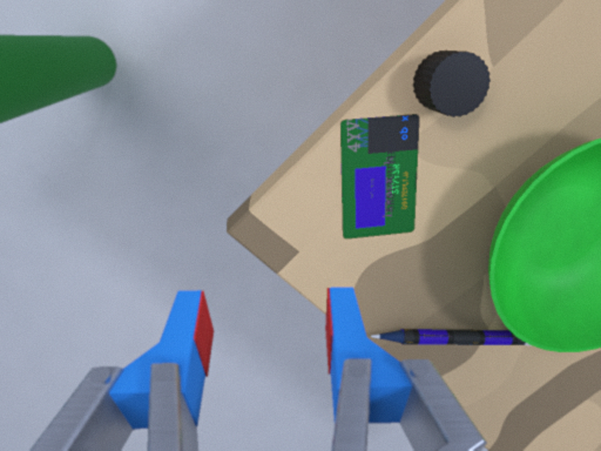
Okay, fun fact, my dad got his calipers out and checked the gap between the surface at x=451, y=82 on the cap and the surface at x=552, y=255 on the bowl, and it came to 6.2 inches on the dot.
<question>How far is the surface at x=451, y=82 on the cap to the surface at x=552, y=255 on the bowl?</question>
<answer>6.2 inches.</answer>
